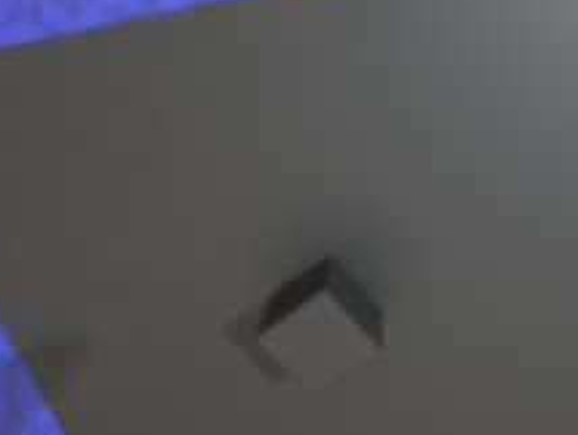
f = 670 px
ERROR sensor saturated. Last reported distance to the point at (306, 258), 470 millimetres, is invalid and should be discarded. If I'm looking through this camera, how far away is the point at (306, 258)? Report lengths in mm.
390 millimetres

